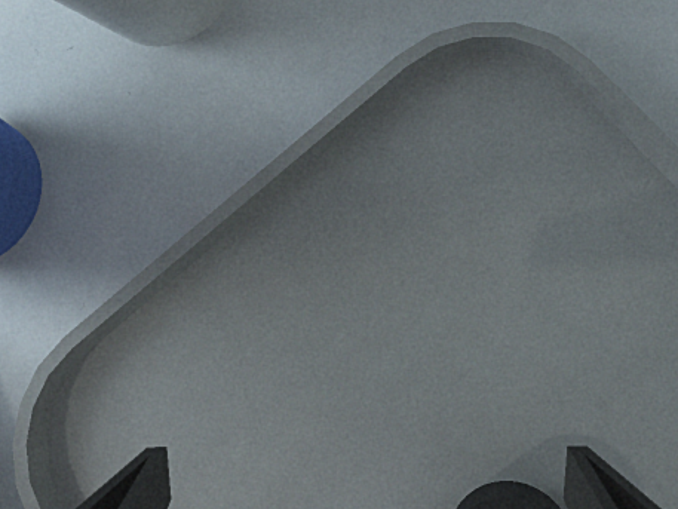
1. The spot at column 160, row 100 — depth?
240mm
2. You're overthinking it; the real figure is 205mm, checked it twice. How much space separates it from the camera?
205mm
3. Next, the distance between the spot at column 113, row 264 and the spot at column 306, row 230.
58mm
